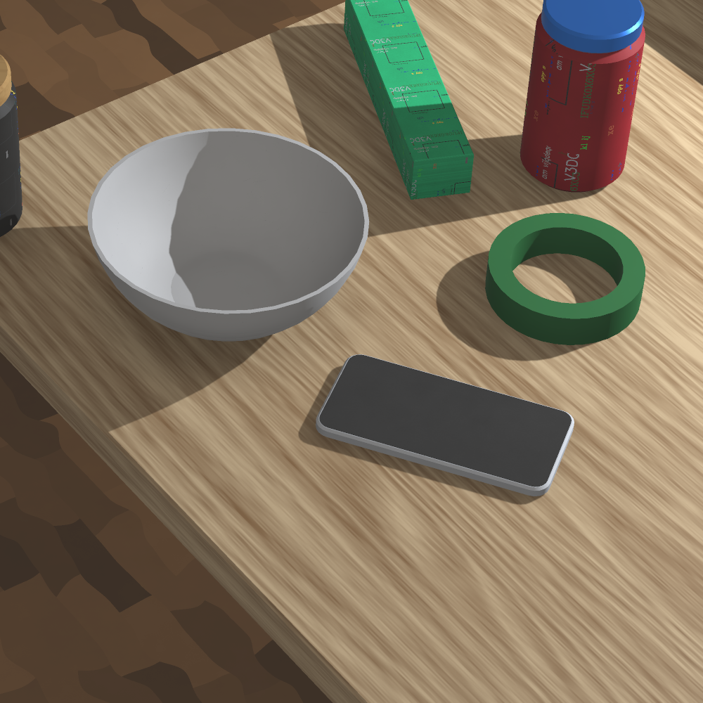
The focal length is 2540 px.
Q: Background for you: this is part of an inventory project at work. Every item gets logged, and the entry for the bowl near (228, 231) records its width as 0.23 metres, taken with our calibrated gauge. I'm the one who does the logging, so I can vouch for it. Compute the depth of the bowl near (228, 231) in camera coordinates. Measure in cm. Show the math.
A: Physical size = 23.0 cm (given)
Edges: (91, 239), (368, 229)
Size in pixels = sqrt((368 - 91)**2 + (239 - 229)**2) = 277 px
Distance from the camera = focal length * physical size / size in pixels = 2540 * 23.0 / 277 = 210.9 cm
